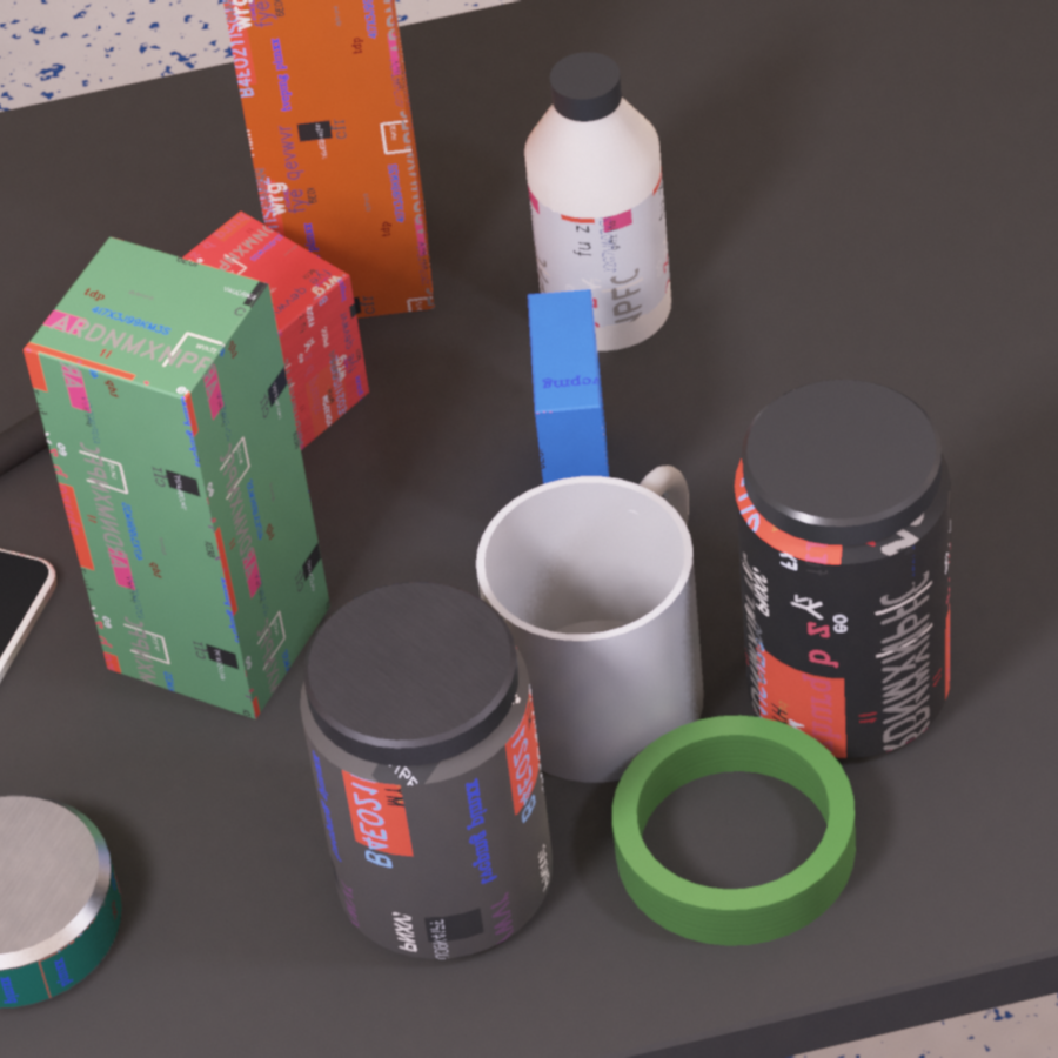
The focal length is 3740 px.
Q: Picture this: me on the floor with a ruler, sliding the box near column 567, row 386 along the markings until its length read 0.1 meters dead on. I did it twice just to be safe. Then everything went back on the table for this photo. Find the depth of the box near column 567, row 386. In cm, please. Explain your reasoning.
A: True size = 10.0 cm (as stated)
Endpoints: (557, 291), (575, 476)
Size in the image = sqrt((575 - 557)**2 + (476 - 291)**2) = 186 px
Distance from the camera = focal length * true size / size in the image = 3740 * 10.0 / 186 = 201.1 cm
